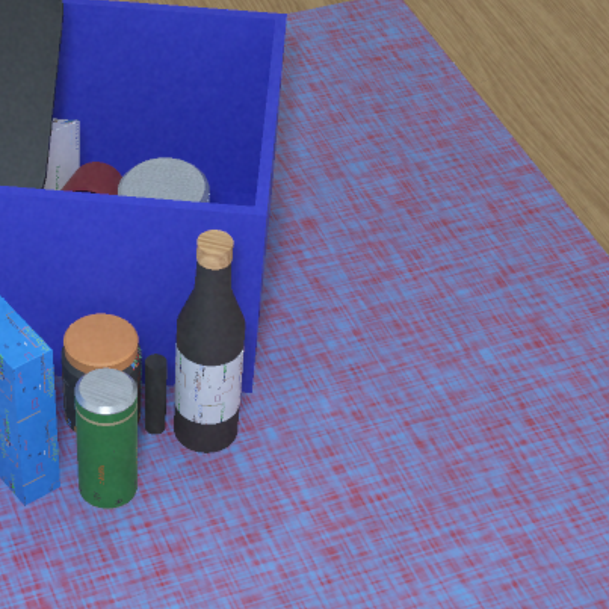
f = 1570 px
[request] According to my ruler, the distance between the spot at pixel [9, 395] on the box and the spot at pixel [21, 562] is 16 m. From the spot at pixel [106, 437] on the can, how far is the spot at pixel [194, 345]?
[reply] My estimate is 11 centimeters.
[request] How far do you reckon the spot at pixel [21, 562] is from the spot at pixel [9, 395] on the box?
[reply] That 16 m doesn't fit this picture. I'd estimate 16 centimeters.
